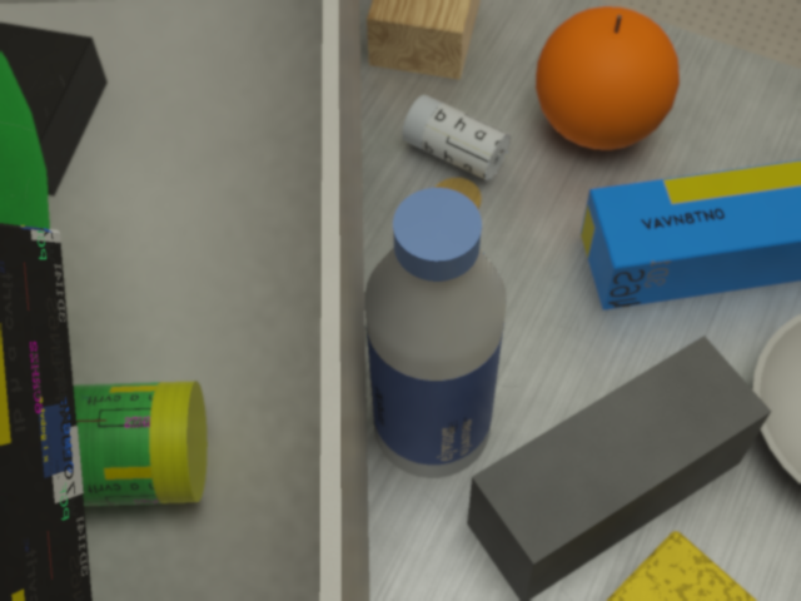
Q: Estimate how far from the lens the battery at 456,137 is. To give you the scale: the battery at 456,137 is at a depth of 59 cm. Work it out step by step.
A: Distance from the camera ~ 59.0 cm (from the question)
So the depth is 59.0 cm.
